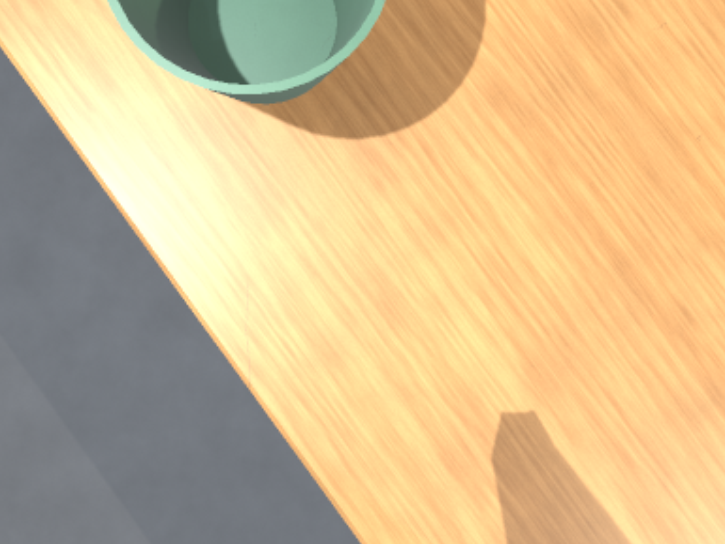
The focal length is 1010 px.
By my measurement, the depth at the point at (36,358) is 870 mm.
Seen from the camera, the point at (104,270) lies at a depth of 874 mm.
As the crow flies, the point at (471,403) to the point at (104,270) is 630 mm.
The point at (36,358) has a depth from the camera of 870 mm.
